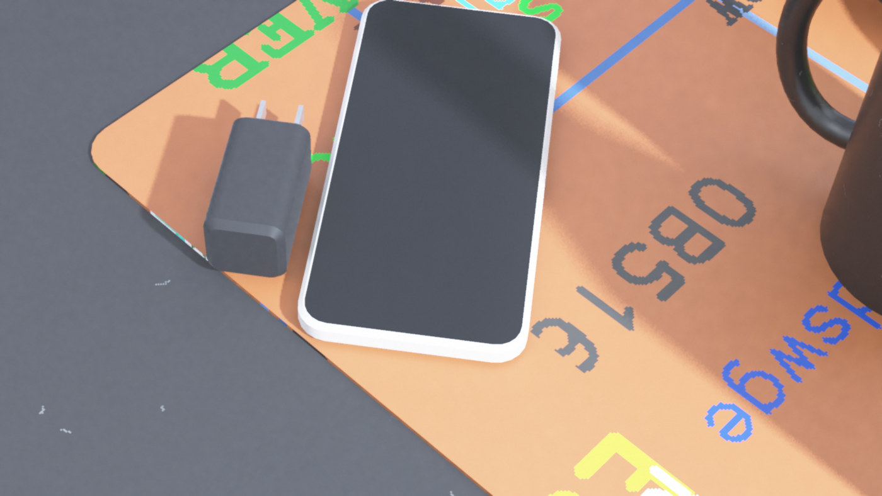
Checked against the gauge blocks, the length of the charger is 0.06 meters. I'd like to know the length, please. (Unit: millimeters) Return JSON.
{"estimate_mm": 60}
